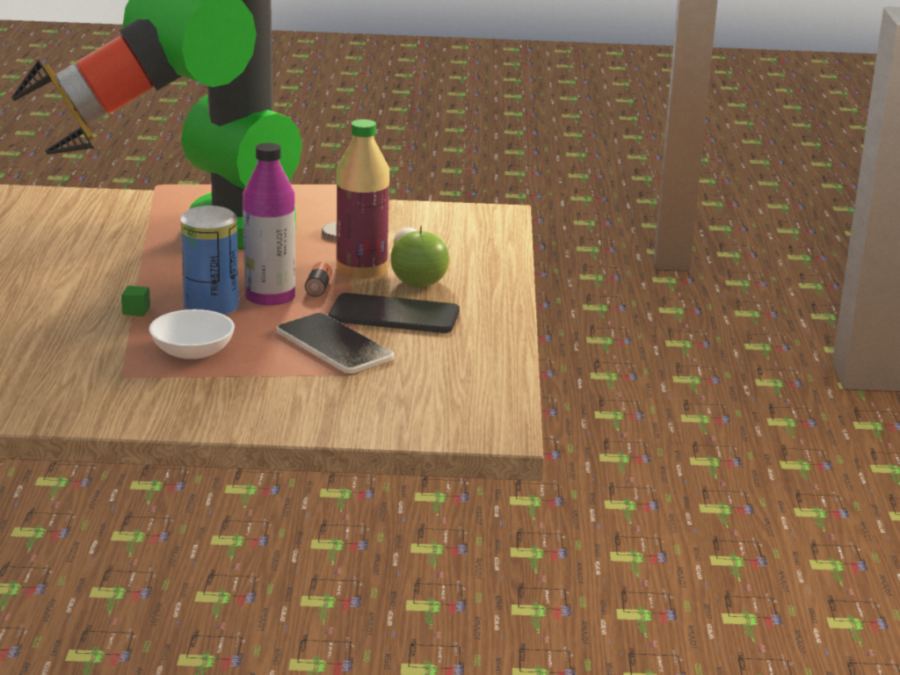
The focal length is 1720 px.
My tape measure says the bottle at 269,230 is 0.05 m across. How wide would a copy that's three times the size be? 0.15 m.
